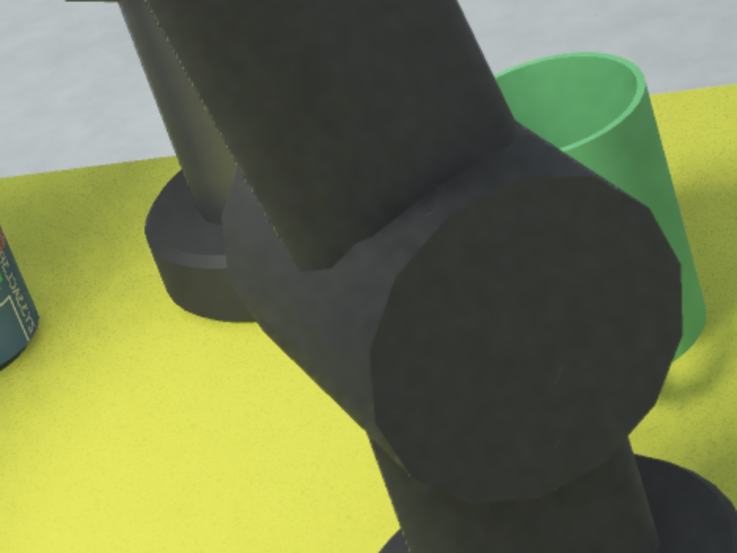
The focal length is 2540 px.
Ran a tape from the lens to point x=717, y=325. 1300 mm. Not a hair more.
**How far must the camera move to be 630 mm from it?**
670 mm

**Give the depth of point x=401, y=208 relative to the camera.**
around 942 mm

